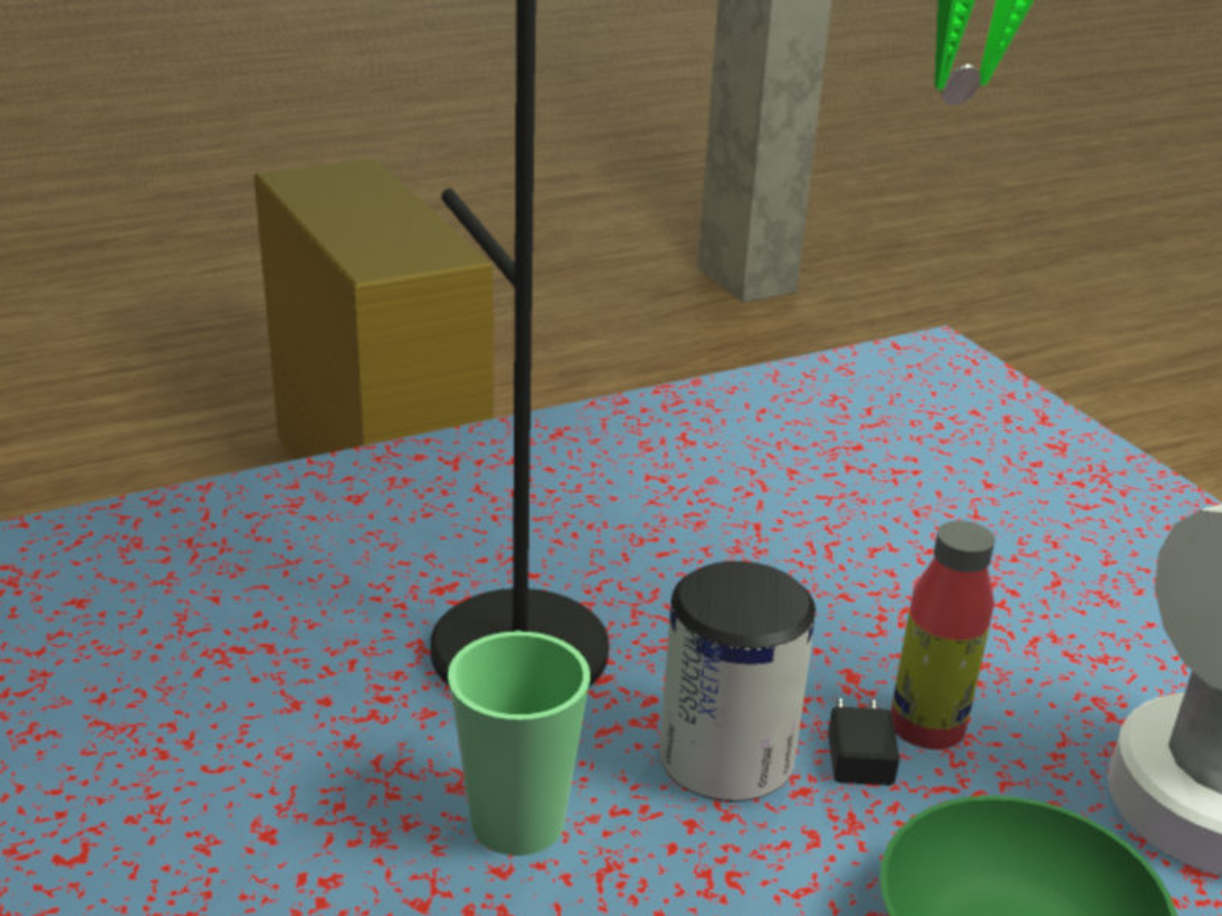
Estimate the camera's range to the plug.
approximately 817 mm
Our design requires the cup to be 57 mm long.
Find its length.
approximately 111 mm
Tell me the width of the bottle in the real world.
approximately 42 mm
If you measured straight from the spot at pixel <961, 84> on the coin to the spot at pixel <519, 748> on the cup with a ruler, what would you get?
approximately 485 mm
